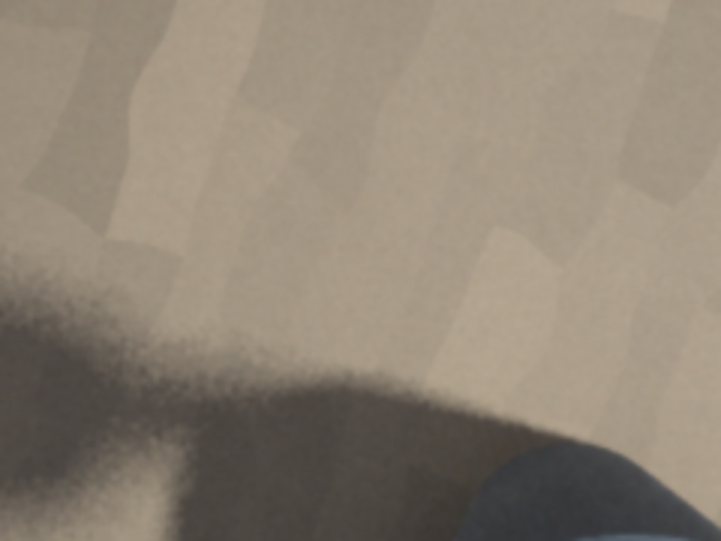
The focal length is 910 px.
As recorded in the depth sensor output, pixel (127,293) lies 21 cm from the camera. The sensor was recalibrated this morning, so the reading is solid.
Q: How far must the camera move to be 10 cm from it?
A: 11 cm
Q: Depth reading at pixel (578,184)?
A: 19.5 cm
